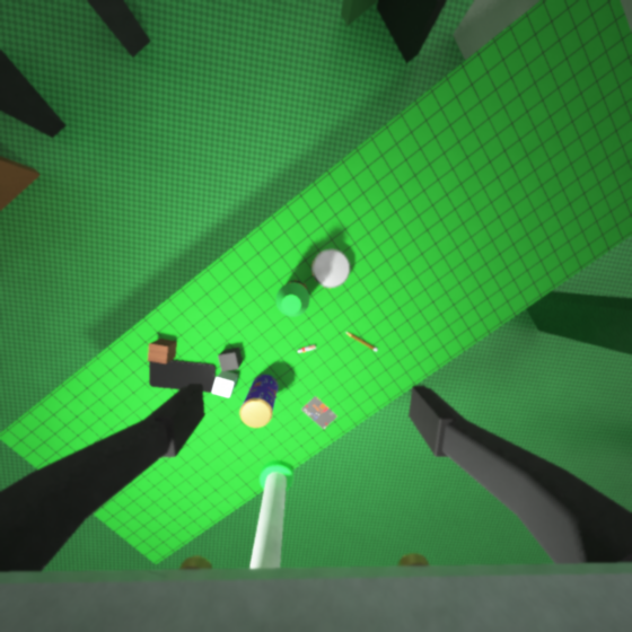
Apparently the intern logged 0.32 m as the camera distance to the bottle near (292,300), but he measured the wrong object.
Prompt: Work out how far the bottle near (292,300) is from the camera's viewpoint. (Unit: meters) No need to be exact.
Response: Roughly 0.37 m from the viewpoint.

